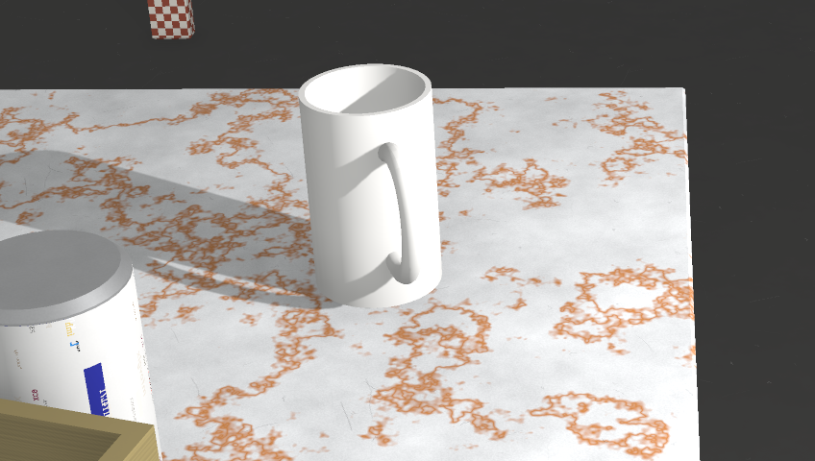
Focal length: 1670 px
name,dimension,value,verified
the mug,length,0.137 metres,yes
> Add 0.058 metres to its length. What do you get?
That comes to 0.195 metres.
